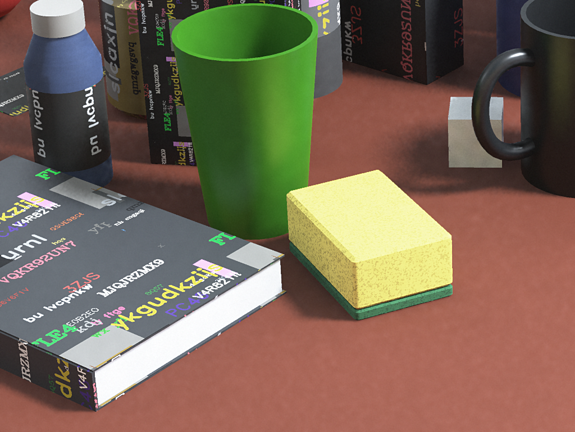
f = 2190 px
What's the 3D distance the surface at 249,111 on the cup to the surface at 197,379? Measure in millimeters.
159 mm.

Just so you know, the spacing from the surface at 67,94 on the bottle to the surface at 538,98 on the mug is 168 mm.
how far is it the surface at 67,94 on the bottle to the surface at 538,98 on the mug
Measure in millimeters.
168 mm.

